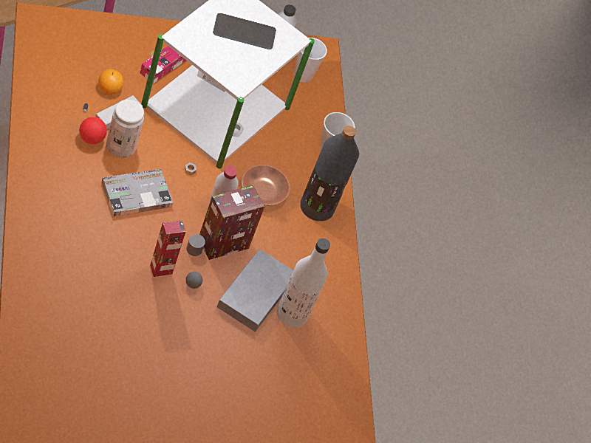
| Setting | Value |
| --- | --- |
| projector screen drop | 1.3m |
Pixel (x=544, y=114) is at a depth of 5.62m.
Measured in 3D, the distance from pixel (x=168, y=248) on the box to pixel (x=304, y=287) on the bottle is 0.32m.
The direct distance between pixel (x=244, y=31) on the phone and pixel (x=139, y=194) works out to 0.47m.
